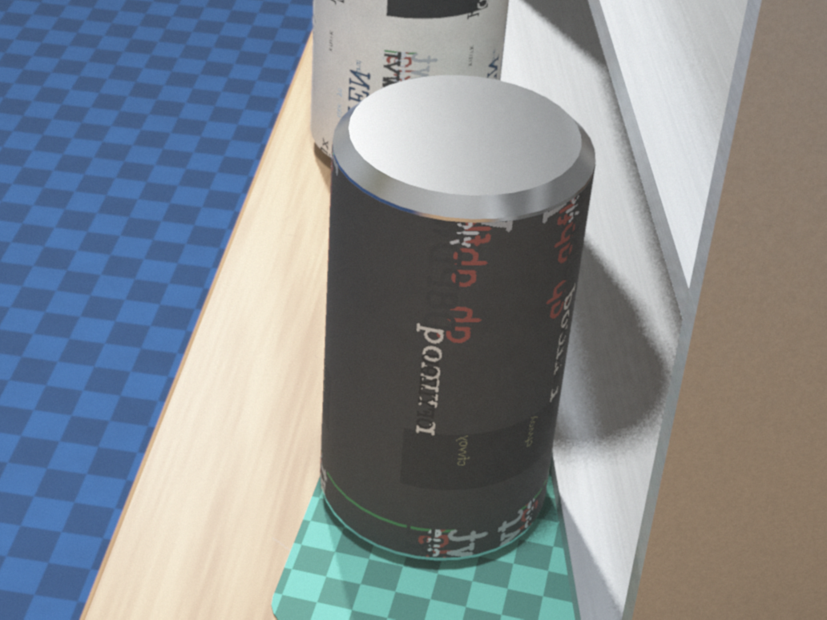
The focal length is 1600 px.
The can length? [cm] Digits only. 13.2
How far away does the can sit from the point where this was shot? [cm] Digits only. 39.1
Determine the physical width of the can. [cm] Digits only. 6.4
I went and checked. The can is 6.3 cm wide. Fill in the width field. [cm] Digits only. 6.3
